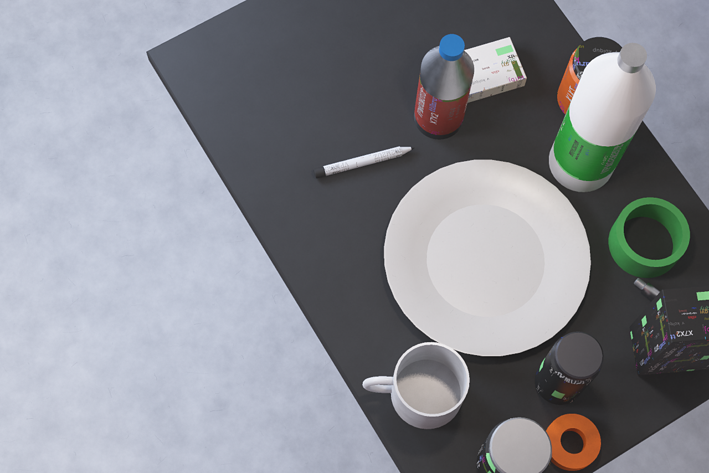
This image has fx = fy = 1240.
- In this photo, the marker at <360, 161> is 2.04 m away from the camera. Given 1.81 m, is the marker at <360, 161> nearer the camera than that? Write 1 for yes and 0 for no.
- 0
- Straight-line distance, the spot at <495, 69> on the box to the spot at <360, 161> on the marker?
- I get 0.28 m.
